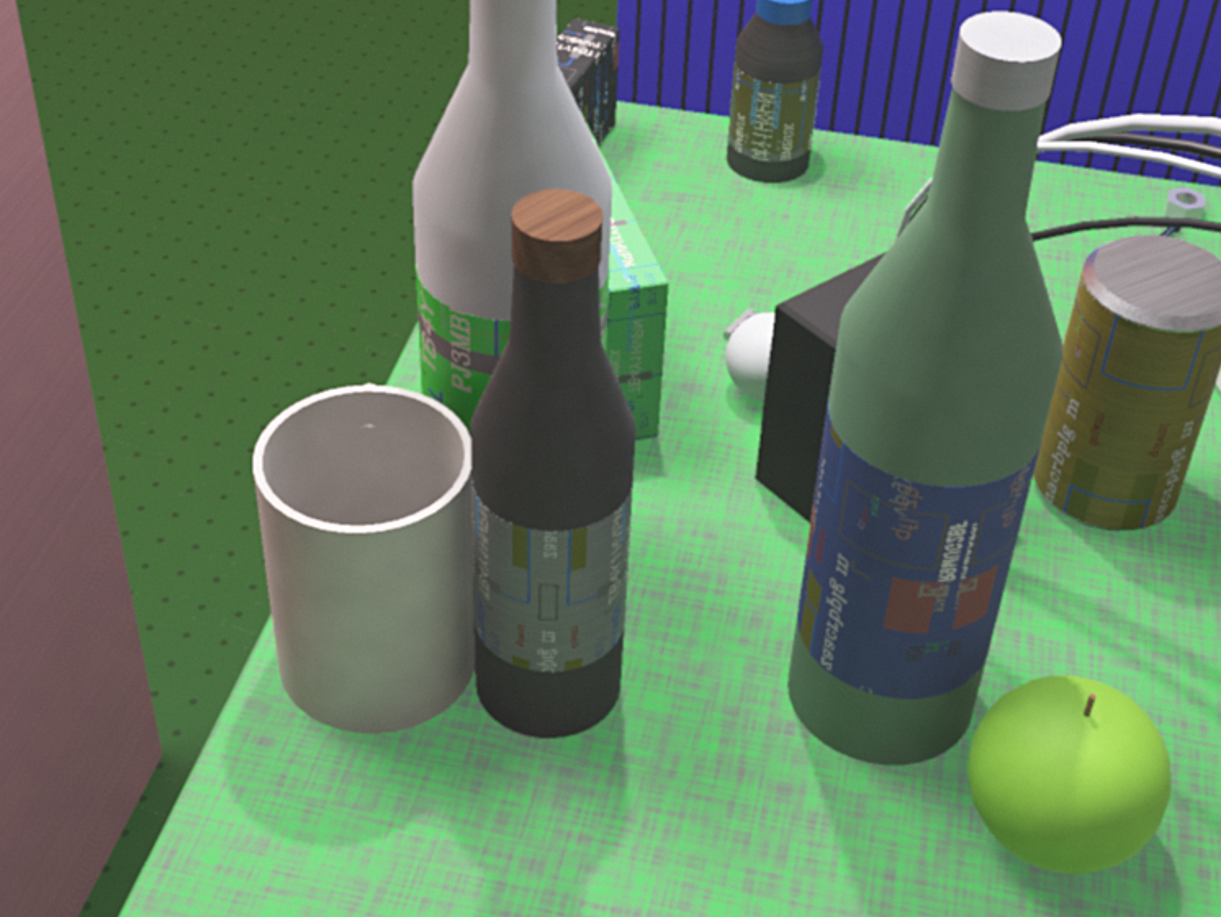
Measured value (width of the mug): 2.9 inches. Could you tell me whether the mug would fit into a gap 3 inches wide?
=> Yes
